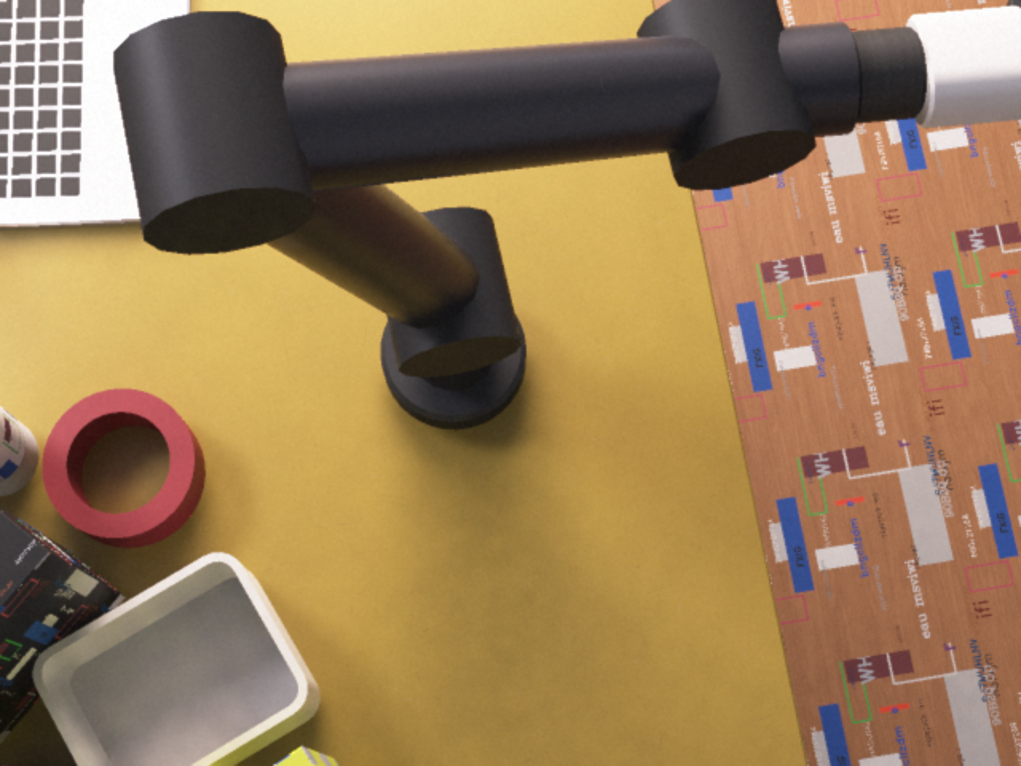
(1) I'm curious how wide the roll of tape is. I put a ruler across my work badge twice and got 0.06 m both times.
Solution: 0.12 m
